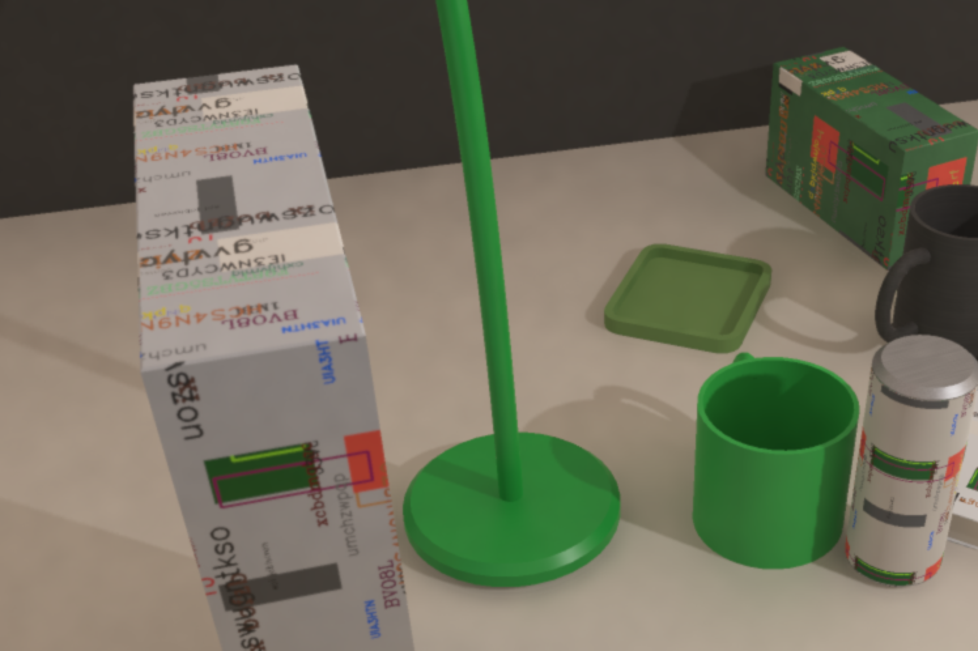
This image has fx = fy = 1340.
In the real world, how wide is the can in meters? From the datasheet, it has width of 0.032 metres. 0.032 metres
